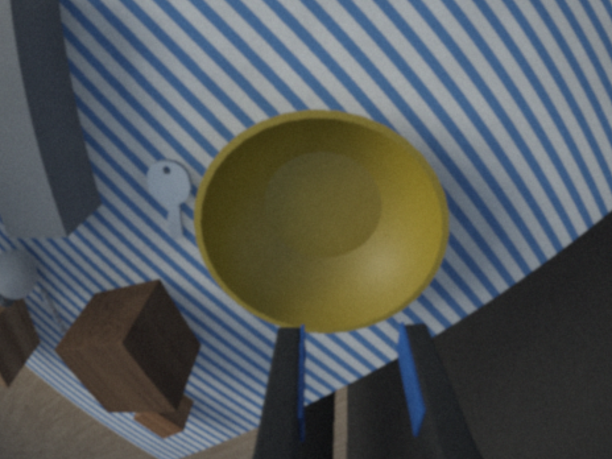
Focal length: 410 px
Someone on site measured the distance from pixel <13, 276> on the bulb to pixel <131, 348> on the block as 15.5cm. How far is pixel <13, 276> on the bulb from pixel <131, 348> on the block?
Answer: 15.5cm.
